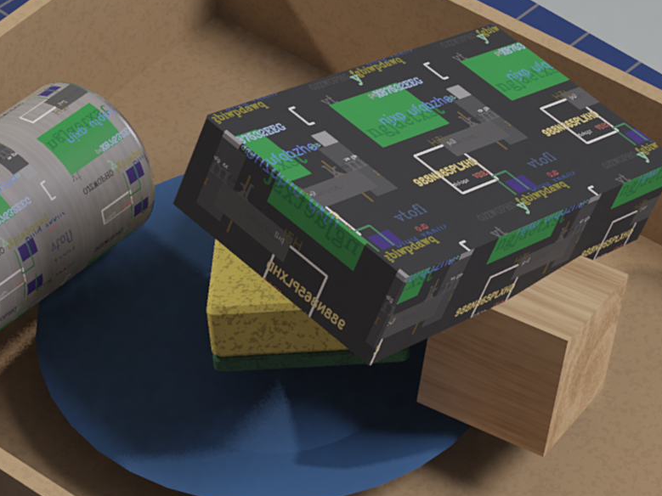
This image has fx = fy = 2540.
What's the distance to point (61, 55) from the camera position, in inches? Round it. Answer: 41 inches
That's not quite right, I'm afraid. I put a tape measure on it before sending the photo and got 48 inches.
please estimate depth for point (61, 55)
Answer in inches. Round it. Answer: 48 inches
